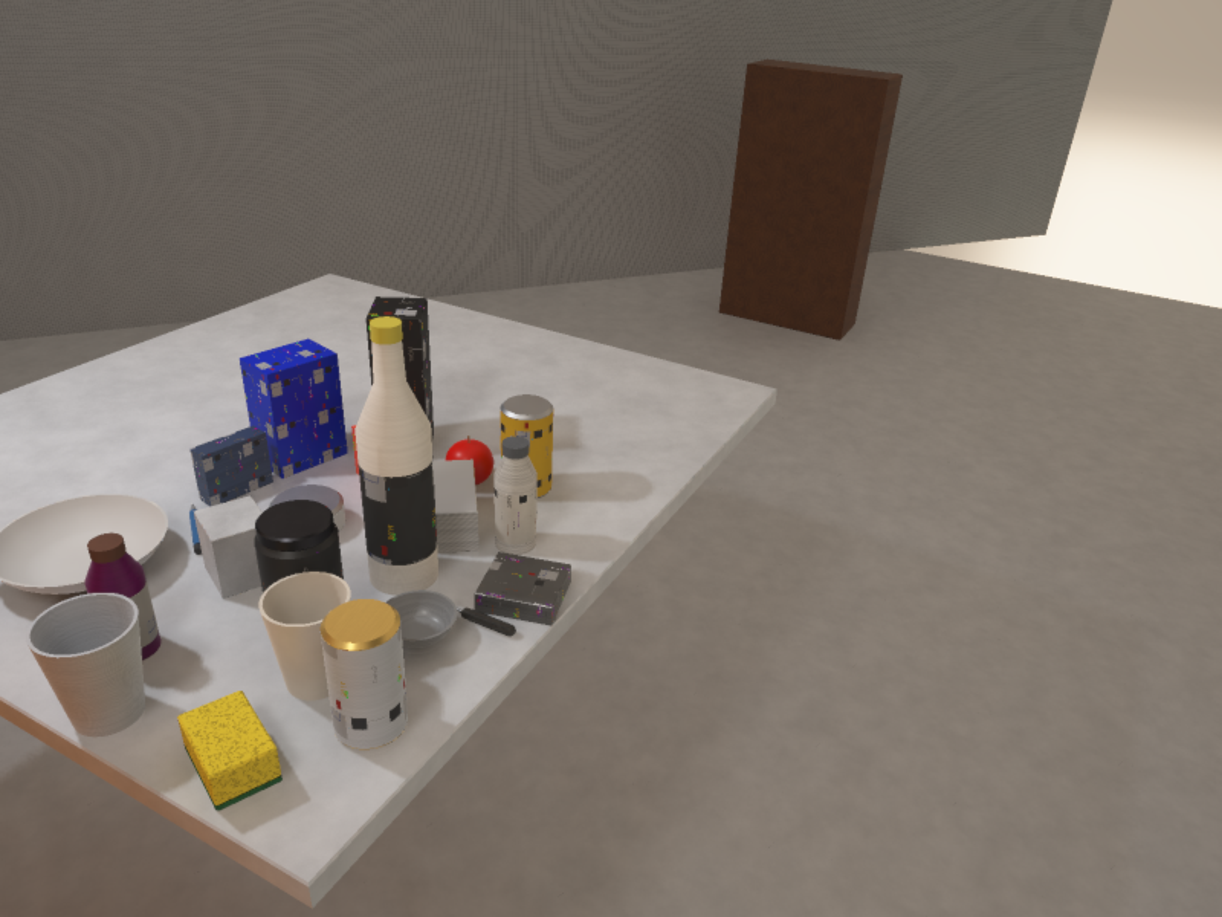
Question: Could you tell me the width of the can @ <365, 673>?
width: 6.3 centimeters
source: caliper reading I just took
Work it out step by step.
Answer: Actual size = 6.3 cm (from the question)
So the width is 6.3 cm.
